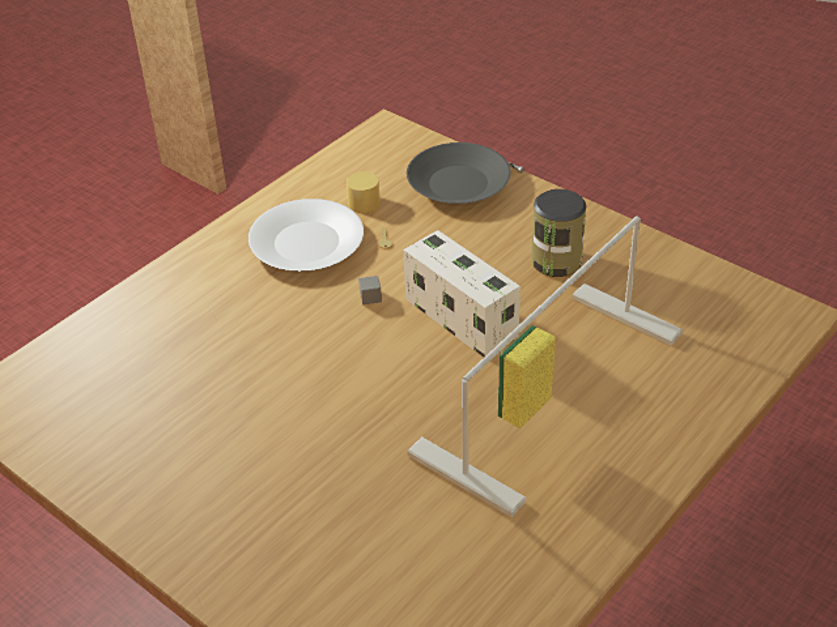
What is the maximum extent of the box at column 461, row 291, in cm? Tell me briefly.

Maybe 19 cm.

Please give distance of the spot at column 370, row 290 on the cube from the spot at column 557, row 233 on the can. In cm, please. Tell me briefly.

Straight line: 28 cm.

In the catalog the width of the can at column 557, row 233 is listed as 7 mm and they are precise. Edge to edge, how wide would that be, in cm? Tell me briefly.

It looks closer to 7 cm, so I'd double-check that 7 mm.

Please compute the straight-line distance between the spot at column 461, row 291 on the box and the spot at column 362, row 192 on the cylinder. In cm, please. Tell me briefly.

33 cm

